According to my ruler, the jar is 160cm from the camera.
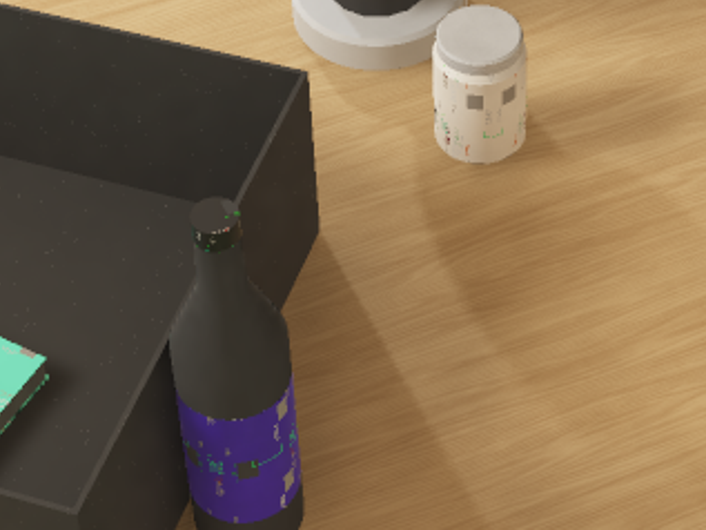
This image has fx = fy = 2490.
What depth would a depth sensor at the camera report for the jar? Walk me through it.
Depth ≈ 160.0 cm, as given
No estimate is needed, so the answer is 160.0 cm.
